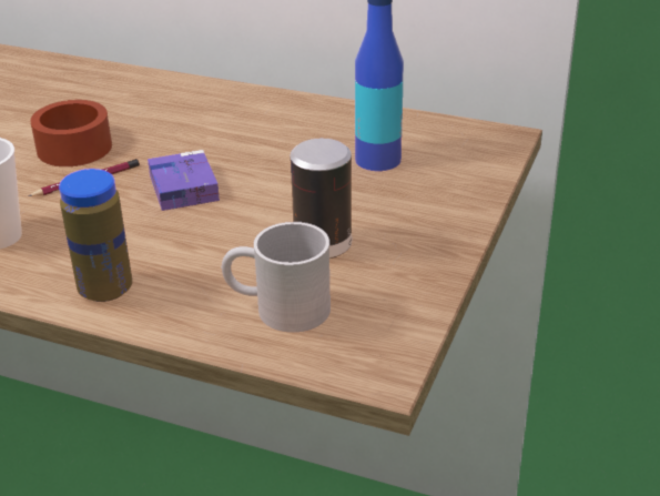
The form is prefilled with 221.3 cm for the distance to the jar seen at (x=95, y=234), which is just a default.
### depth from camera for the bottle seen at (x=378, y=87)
123.5 cm

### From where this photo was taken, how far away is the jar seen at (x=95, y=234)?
103 cm

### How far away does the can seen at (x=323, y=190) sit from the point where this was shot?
108.6 cm

